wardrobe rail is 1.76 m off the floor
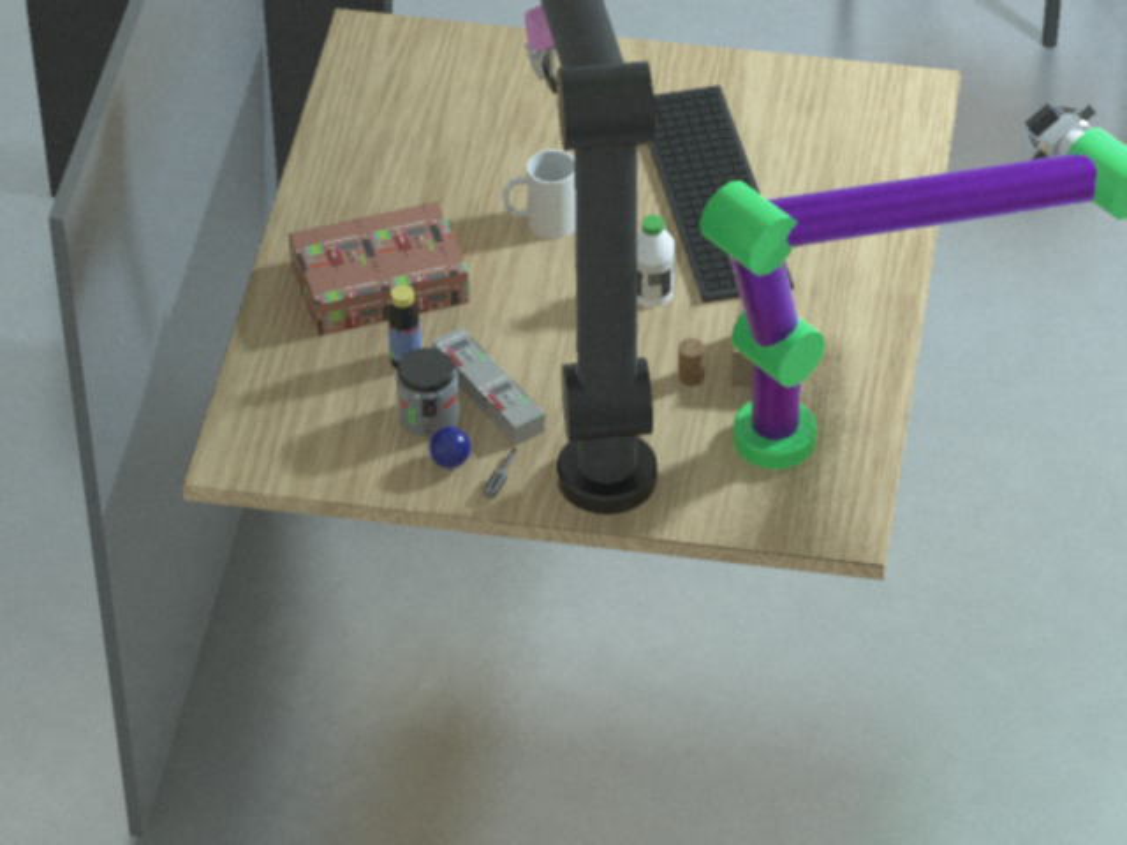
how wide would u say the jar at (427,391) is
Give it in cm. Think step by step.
Depth: about 555.4 cm
Endpoints: (396, 393), (456, 390)
Apparent size = sqrt((456 - 396)^2 + (393 - 390)^2) = 60 px
Focal length: about 4170 px
Physical size = depth * apparent size / focal length = 555.4 * 60 / 4170 = 8.0 cm
